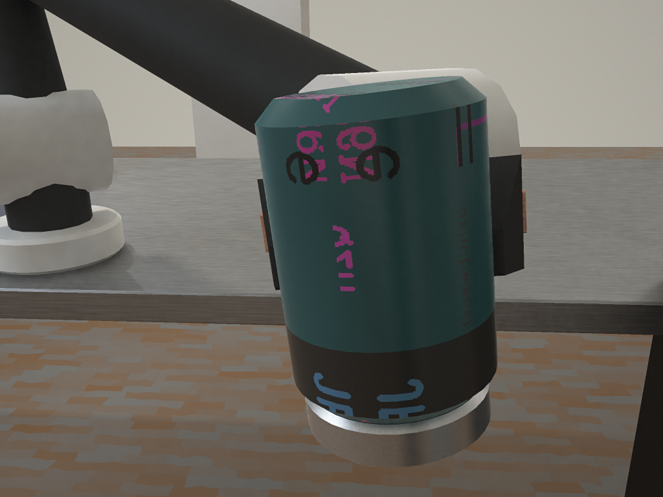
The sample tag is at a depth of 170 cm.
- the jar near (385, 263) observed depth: 15 cm
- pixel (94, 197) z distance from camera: 86 cm
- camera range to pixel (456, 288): 16 cm
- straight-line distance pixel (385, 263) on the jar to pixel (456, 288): 2 cm
